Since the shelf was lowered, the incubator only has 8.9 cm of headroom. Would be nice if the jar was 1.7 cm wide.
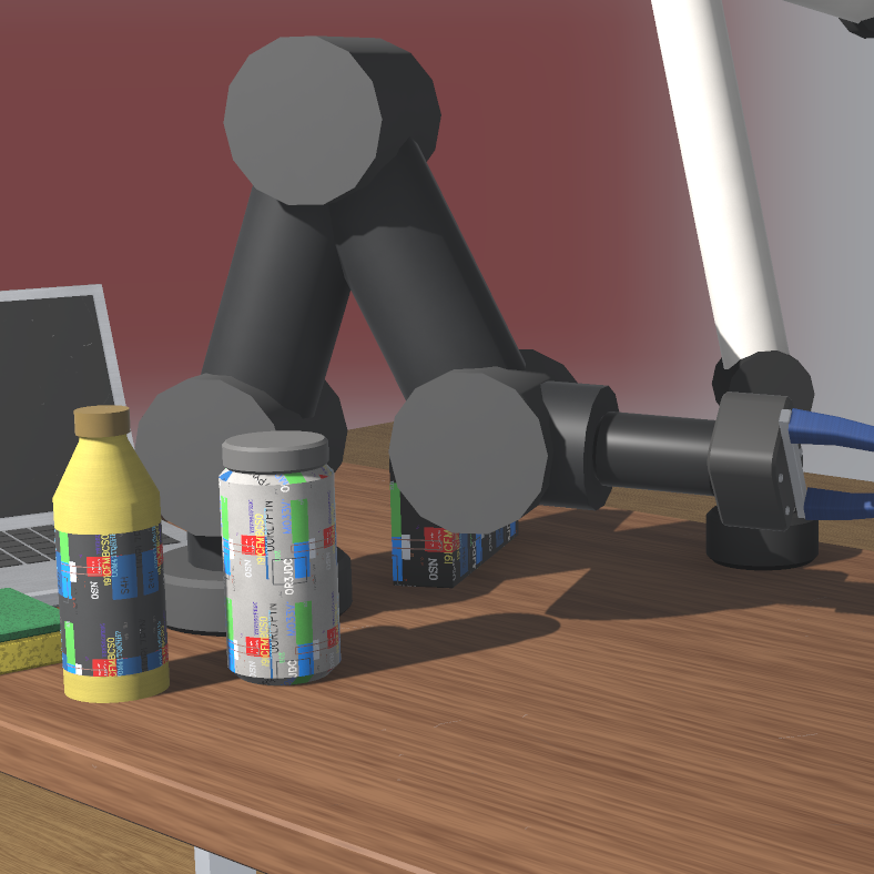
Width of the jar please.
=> 6.3 cm.
